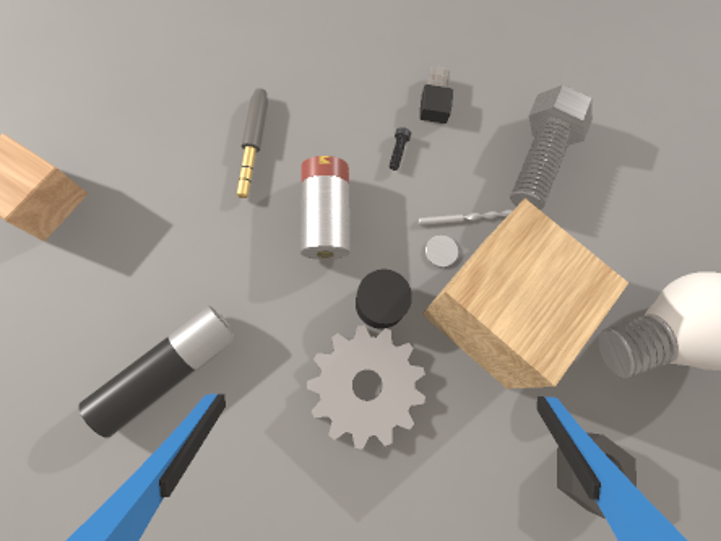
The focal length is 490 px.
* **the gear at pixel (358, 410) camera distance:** 24 centimeters
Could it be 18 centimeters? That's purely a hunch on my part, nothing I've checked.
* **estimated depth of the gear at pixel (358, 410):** 24 centimeters
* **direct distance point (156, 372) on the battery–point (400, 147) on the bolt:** 17 centimeters
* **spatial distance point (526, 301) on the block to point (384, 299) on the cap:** 7 centimeters
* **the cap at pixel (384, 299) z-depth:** 24 centimeters
